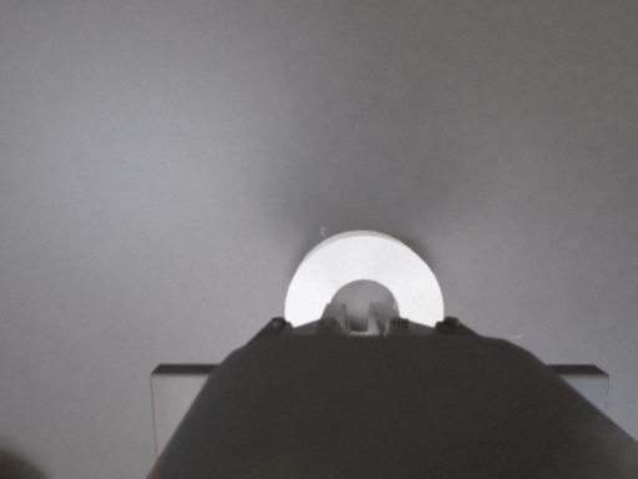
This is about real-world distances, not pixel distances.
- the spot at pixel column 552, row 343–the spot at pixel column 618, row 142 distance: 0.098 meters
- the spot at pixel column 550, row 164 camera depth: 0.178 meters
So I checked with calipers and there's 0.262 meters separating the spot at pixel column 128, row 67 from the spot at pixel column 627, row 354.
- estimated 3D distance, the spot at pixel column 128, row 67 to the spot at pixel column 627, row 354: 0.262 meters
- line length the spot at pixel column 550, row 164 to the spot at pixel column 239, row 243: 0.143 meters
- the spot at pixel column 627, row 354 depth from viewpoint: 0.181 meters
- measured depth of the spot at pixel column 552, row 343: 0.182 meters
